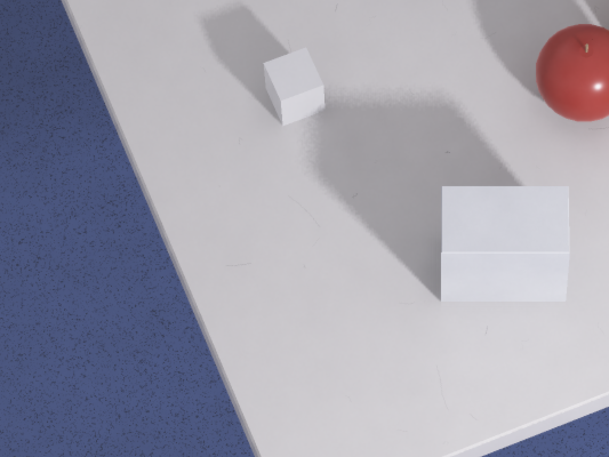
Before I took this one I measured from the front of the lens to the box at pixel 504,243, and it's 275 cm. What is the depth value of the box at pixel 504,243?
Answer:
275 cm
